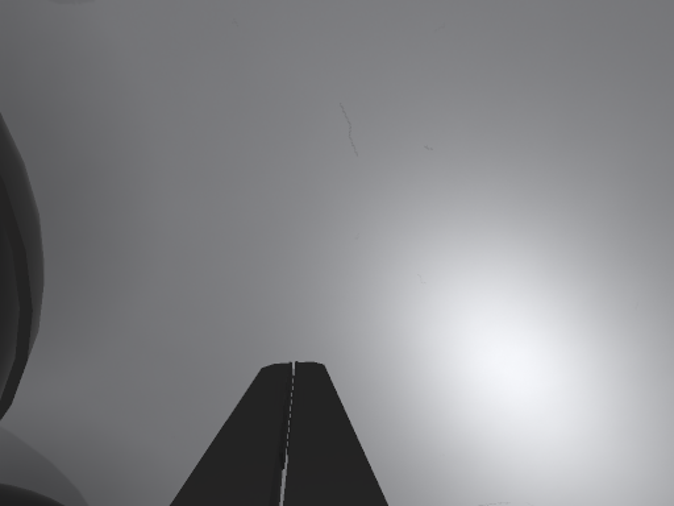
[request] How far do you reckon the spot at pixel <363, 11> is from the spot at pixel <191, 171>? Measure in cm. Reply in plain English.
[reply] Somewhere around 7.7 cm.
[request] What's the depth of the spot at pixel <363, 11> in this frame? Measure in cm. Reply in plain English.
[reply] Depth: 13.7 cm.
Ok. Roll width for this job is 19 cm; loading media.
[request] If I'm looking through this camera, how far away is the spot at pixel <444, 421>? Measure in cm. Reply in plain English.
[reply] The depth is 20.8 cm.
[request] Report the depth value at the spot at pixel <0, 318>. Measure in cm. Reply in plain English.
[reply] I'd estimate 14.9 cm.
